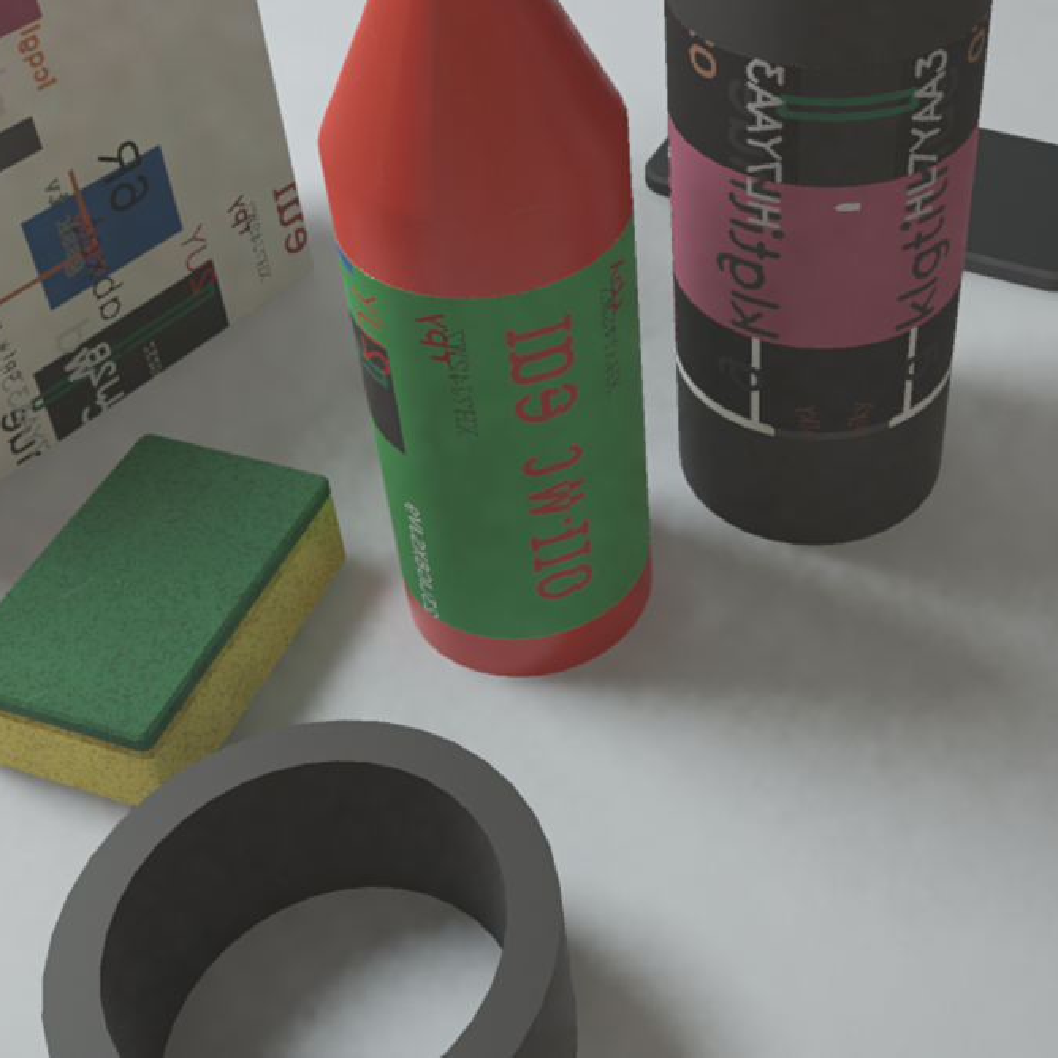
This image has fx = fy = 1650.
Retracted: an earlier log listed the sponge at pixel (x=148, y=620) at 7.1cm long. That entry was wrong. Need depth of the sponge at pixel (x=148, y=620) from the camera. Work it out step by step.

Physical span ≈ 9.4 cm
Opposite edges: (26, 771), (286, 468)
Span in pixels = √((286 - 26)² + (771 - 468)²) = 399 px
Distance = focal length × physical span / span in pixels = 1650 × 9.4 / 399 = 38.9 cm
